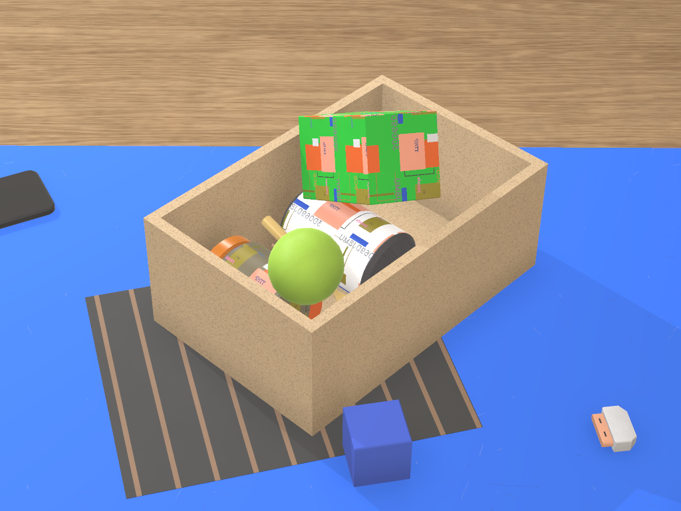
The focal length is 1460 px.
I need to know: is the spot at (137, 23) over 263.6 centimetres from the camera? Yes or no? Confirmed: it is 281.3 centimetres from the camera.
yes

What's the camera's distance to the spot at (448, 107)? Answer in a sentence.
The camera is 261.3 centimetres from the spot at (448, 107).

